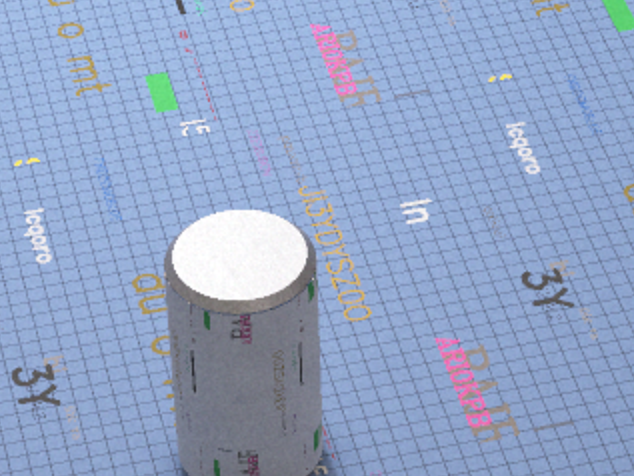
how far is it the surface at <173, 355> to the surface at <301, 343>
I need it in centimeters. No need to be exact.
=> roughly 6cm
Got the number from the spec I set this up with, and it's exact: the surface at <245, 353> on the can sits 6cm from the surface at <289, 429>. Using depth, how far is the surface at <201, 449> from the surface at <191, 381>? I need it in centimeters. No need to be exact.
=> roughly 4cm
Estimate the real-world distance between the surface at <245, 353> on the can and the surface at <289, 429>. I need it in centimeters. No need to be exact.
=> 6cm
